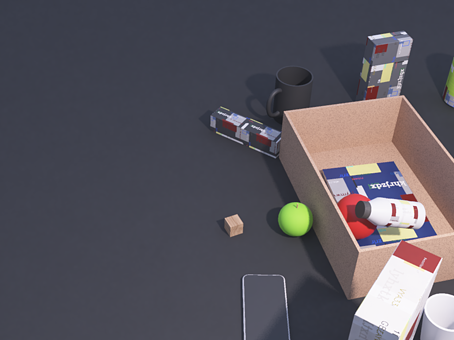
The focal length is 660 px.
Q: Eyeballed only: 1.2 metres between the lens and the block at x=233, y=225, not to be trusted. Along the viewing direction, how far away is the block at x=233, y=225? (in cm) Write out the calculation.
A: True size ≈ 3.4 cm
Edges: (225, 228), (242, 222)
Apparent size = √((242 − 225)² + (228 − 222)²) = 18 px
Depth = focal length × true size / apparent size = 660 × 3.4 / 18 = 124.7 cm
